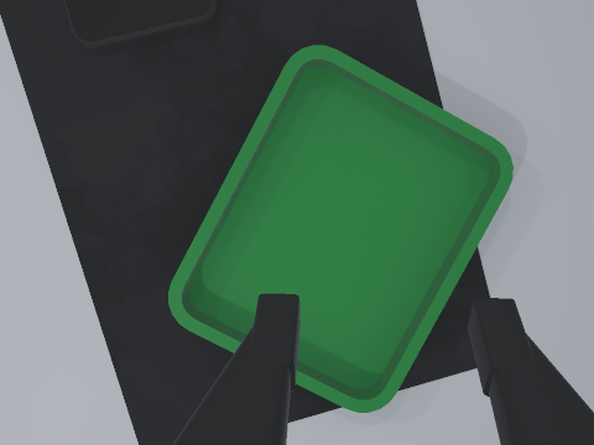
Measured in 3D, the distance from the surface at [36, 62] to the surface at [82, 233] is 9.3 cm.
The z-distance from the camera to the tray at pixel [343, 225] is 30.8 cm.
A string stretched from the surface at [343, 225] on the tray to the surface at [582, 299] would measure 14.7 cm.
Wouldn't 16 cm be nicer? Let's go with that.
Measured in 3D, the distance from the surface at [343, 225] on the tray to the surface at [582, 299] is 14.7 cm.
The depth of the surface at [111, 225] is 31.1 cm.
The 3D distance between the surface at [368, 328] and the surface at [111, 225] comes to 15.2 cm.
